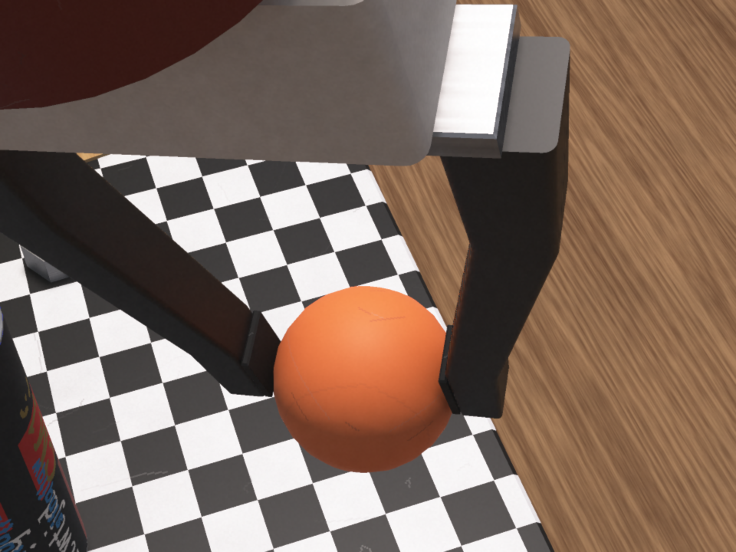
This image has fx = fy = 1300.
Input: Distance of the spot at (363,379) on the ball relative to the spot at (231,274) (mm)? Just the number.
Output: 273
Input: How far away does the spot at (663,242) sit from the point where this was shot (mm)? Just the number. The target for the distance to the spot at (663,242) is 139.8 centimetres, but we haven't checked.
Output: 1366
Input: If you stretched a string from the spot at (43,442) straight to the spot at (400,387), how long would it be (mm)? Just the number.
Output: 166
